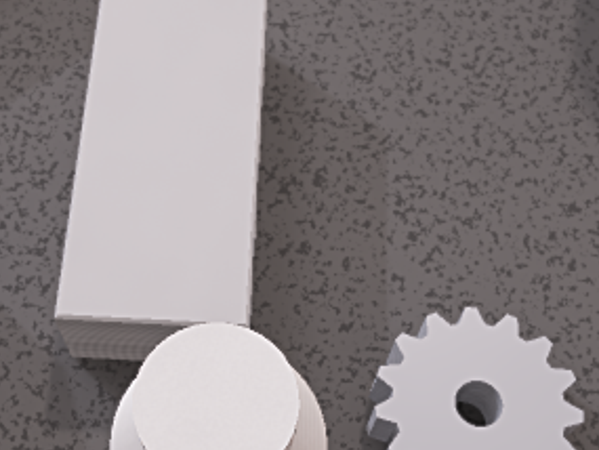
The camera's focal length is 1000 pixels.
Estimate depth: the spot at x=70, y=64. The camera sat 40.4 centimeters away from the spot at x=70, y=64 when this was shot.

40.4 centimeters

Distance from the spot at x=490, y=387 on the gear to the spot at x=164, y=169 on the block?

13 centimeters

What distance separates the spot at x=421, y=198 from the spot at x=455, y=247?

2.3 centimeters

